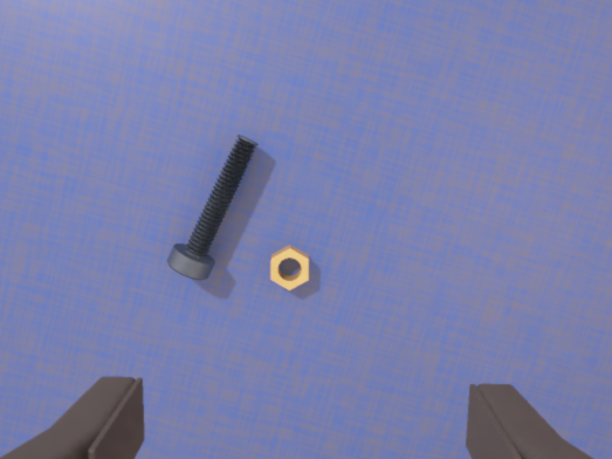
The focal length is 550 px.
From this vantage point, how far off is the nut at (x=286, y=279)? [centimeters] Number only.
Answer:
29
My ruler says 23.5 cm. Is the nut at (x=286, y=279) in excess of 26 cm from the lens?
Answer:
No
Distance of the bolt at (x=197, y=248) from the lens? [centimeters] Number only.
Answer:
22.6
